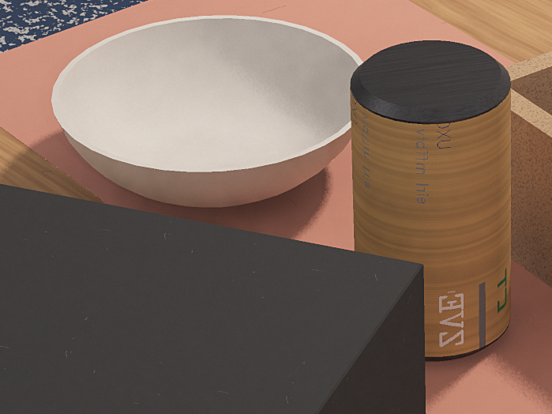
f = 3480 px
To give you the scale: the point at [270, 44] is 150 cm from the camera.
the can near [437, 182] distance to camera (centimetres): 129
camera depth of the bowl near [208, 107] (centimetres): 150
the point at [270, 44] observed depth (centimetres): 150
